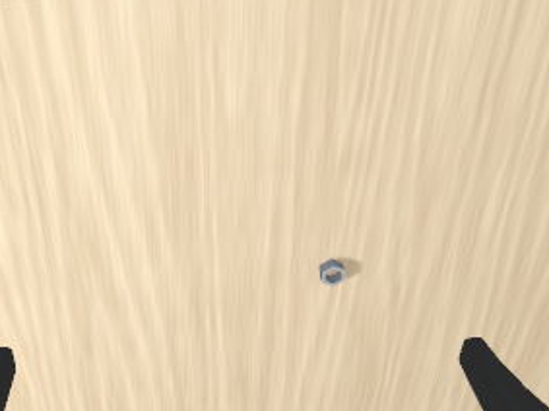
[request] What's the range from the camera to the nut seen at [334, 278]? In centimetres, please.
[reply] The depth is 25.5 cm.
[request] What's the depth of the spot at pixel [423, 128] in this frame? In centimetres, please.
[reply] About 22.4 cm from the camera.
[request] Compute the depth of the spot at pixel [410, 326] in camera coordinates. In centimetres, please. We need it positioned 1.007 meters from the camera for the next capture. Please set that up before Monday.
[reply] Depth: 28.1 cm.
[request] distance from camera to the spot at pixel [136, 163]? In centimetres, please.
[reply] It's roughly 21.5 cm from the lens.
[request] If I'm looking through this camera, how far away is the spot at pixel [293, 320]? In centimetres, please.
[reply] It's about 27 cm away.
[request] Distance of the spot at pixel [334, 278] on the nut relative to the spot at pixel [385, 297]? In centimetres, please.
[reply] approx 2.8 cm
